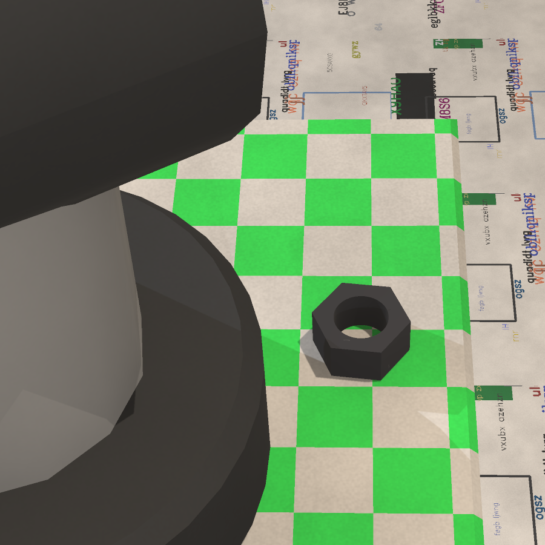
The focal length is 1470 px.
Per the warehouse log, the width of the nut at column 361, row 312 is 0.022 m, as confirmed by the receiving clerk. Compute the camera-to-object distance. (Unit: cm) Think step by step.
Physical span = 2.2 cm (your figure)
Edges: (312, 327), (410, 335)
Span in the image = √((410 − 312)² + (335 − 327)²) = 98 px
Depth = focal length × physical span / span in the image = 1470 × 2.2 / 98 = 33.0 cm
